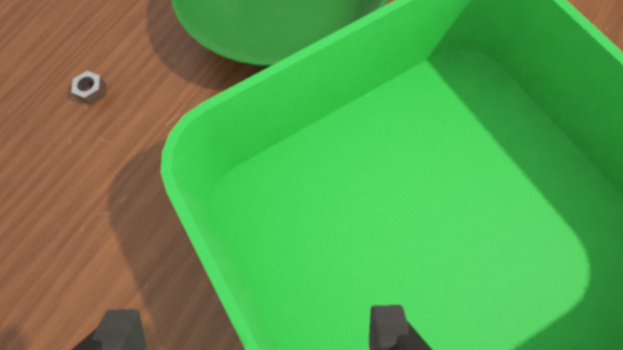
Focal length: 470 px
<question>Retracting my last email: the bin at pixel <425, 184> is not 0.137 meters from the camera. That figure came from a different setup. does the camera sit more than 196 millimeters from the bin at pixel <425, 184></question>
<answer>yes</answer>
